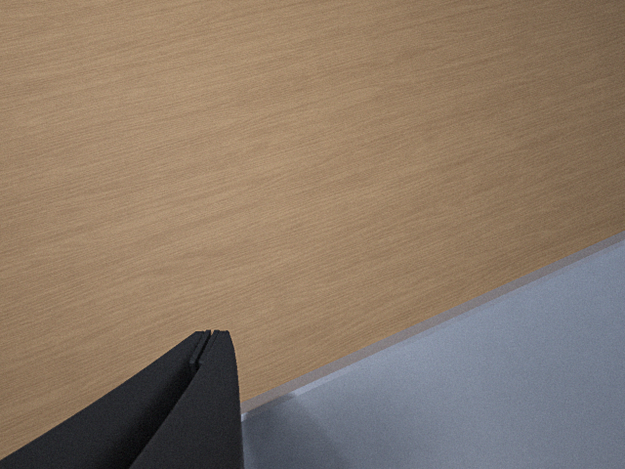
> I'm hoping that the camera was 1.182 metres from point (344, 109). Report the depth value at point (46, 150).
0.776 metres.
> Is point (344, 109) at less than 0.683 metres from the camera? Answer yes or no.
No.
